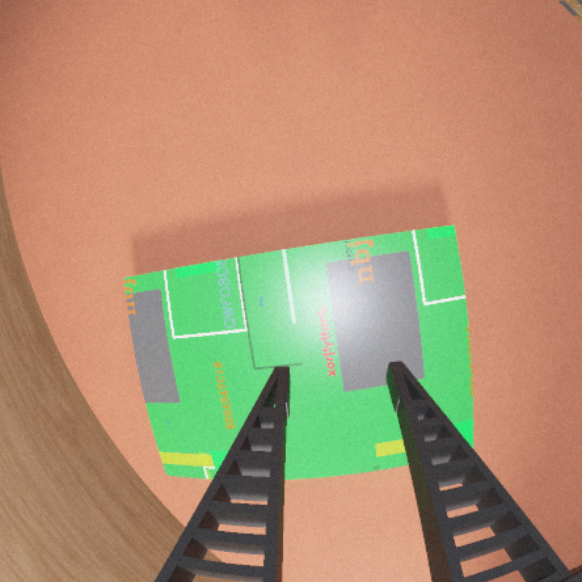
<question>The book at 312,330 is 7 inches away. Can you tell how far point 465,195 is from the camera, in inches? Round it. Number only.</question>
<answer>7</answer>
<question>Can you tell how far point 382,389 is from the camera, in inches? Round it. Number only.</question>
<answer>7</answer>
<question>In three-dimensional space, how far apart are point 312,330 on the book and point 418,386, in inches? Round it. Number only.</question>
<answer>4</answer>
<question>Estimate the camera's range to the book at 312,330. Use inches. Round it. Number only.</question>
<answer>7</answer>
